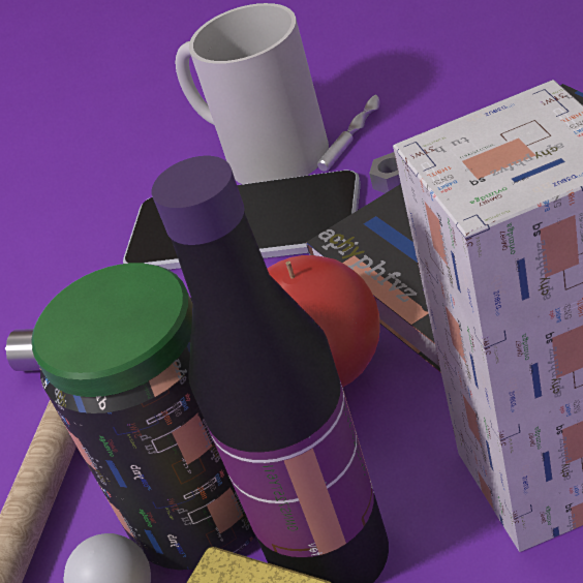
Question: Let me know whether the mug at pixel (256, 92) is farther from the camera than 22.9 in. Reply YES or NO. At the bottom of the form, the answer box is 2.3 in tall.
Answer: YES

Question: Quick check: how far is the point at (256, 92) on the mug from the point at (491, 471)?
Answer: around 13.1 in

